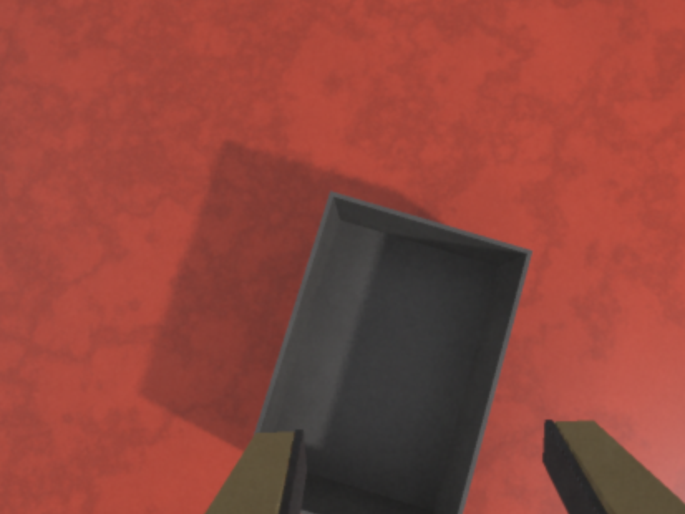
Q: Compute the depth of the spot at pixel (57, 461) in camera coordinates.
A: The camera is 18.4 inches from the spot at pixel (57, 461).
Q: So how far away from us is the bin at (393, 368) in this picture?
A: Estimated at 18.1 inches.
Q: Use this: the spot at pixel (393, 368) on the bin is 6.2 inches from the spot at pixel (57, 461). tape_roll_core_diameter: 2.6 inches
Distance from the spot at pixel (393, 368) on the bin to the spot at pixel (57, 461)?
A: The answer is 6.2 inches.
